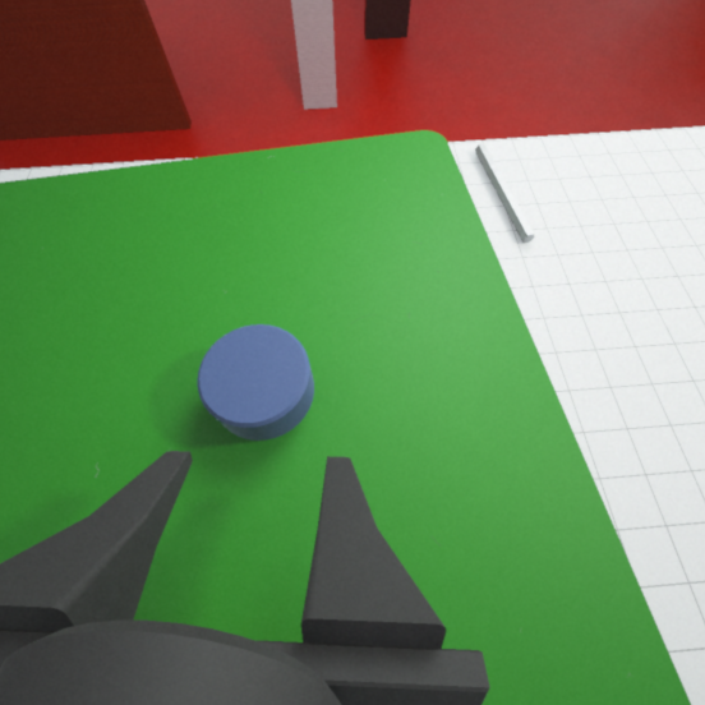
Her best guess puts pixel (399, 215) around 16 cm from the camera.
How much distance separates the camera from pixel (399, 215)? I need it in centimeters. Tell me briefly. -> It's 21.2 cm away.
